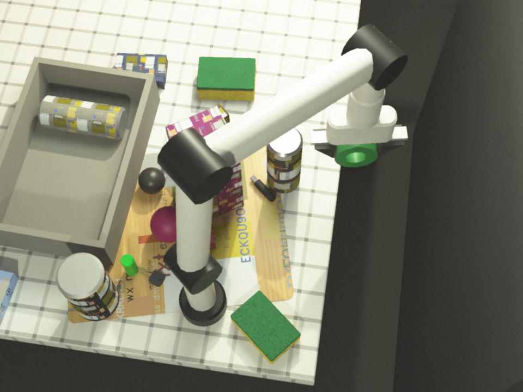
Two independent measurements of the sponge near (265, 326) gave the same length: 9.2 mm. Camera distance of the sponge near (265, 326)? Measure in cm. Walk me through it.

9.2 mm can't be right, so I'll go by the picture.
Real span ≈ 9.2 cm
Edges: (244, 303), (287, 350)
Span in pixels = √((287 − 244)² + (350 − 303)²) = 64 px
Focal length ≈ 770 px
Distance from the camera = focal length × real span ÷ span in pixels = 770 × 9.2 ÷ 64 = 110.7 cm
